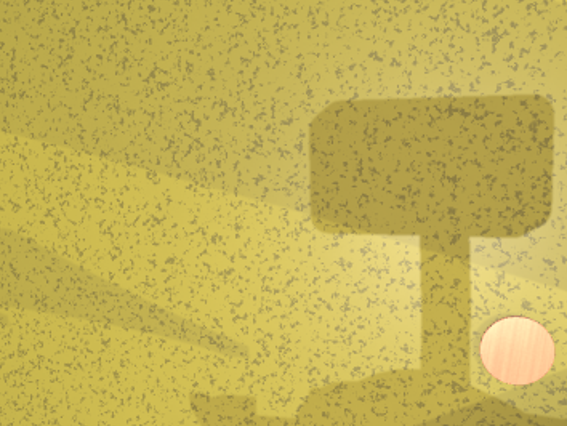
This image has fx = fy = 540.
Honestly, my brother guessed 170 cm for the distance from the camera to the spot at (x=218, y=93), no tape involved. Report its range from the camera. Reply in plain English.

About 19.8 cm from the camera.

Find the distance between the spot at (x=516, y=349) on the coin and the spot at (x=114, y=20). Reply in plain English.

That's roughly 18.3 cm.

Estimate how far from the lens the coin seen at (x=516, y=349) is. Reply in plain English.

Close to 17.1 cm.

